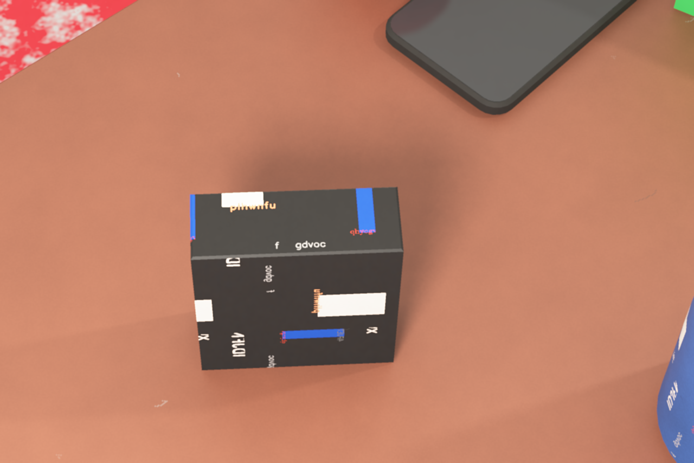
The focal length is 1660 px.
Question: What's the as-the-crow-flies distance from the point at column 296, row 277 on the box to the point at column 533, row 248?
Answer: About 0.129 meters

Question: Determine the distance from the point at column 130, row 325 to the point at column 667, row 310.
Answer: About 0.213 meters

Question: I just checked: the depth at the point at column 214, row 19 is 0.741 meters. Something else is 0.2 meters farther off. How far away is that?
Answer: 0.941 meters

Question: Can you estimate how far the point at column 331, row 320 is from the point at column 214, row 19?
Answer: About 0.187 meters

